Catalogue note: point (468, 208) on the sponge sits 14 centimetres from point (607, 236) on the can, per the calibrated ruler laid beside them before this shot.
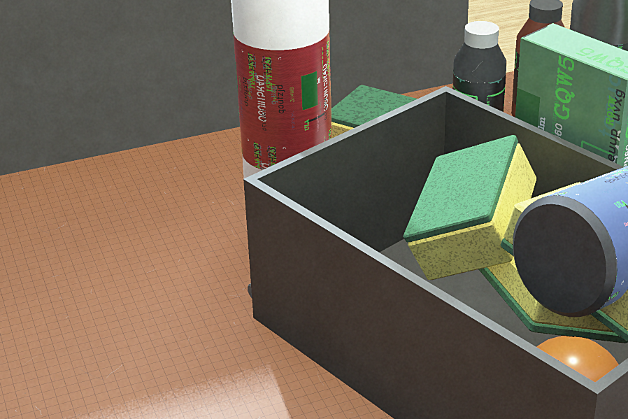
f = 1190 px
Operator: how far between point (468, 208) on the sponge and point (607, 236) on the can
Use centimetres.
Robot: 14 centimetres.
